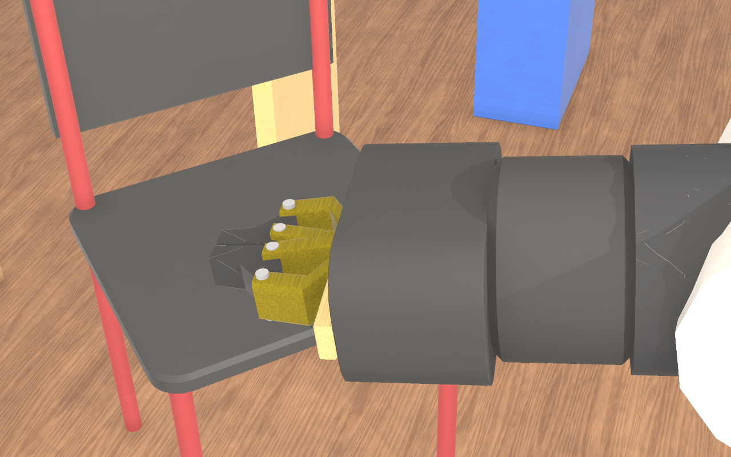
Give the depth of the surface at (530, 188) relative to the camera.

34 centimeters

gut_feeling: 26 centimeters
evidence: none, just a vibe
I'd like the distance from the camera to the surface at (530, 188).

34 centimeters

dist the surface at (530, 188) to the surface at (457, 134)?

221 centimeters

